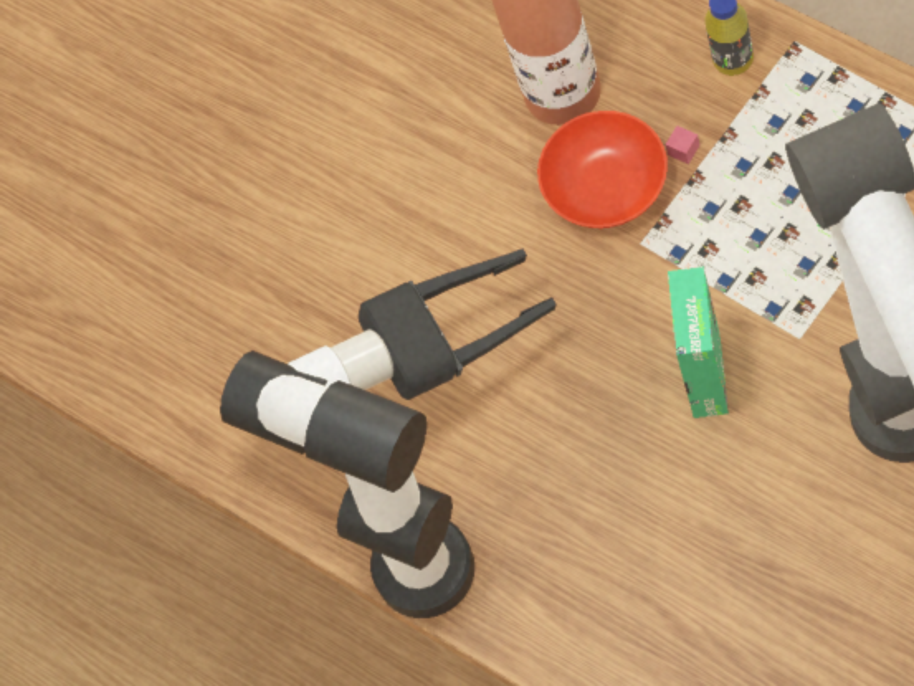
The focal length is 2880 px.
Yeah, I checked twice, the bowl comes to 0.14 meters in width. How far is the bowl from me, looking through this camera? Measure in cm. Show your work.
Real size: about 14.0 cm, as given
Endpoints: (537, 169), (665, 169)
Apparent size = 665 - 537 = 128 px
Distance = focal length * real size / apparent size = 2880 * 14.0 / 128 = 315.0 cm
